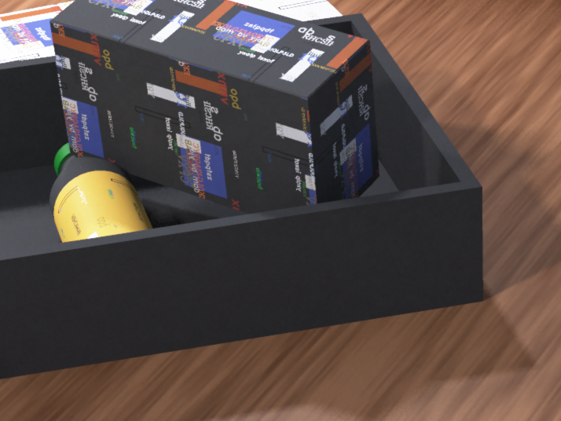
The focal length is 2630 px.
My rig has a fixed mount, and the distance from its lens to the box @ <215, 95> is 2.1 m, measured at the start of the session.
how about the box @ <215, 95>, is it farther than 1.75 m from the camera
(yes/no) yes
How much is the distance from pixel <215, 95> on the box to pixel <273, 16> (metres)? I get 0.09 m.
